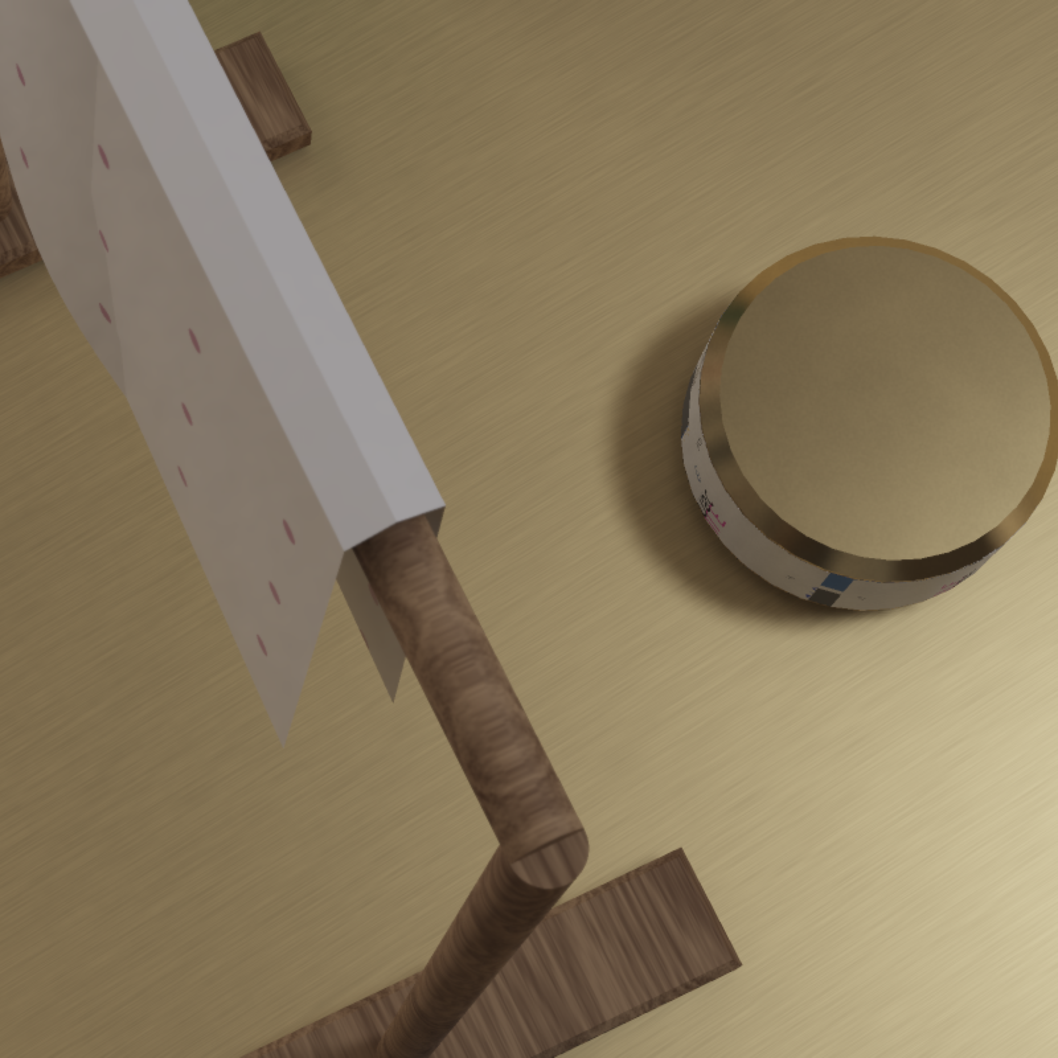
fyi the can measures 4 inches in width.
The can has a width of 4 inches.
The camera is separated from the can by 29 inches.
